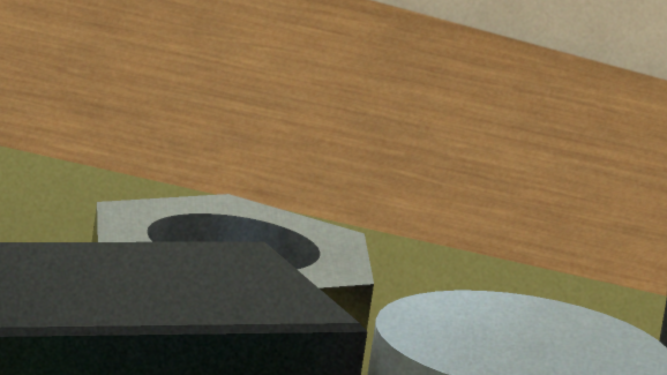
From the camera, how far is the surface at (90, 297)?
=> 0.568 metres
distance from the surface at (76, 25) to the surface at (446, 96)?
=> 0.326 metres
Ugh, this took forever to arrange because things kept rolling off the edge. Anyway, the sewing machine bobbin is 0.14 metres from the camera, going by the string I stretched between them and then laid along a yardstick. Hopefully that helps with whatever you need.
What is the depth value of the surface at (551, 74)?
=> 4.154 metres
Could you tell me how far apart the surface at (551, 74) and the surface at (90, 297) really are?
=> 3.594 metres
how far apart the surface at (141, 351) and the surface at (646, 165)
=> 3.378 metres
